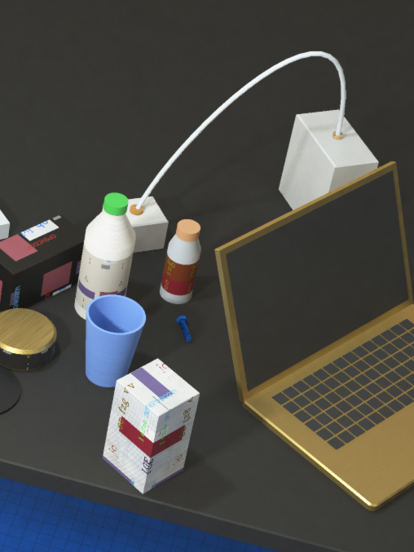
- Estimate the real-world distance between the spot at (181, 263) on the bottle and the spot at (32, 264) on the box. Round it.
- 20 centimetres
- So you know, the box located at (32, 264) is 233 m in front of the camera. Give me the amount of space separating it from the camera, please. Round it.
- Roughly 233 centimetres. The 233 m figure must have the wrong number or unit.
